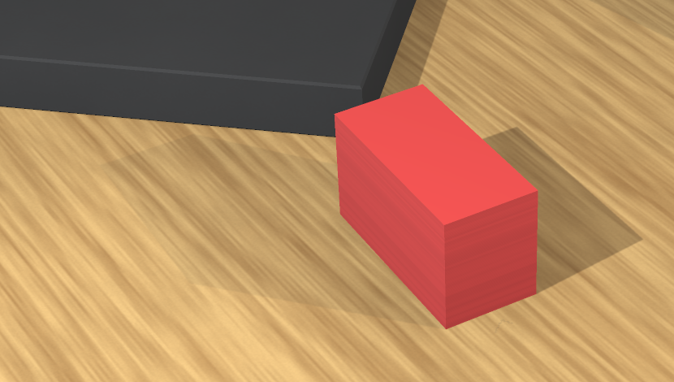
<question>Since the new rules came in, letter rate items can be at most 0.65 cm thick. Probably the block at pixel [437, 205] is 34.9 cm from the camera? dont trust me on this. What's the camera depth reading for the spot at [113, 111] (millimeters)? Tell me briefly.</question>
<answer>The spot at [113, 111] has a depth from the camera of 632 mm.</answer>
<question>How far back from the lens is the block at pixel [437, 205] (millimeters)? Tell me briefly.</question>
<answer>The block at pixel [437, 205] sits 525 mm from the camera.</answer>
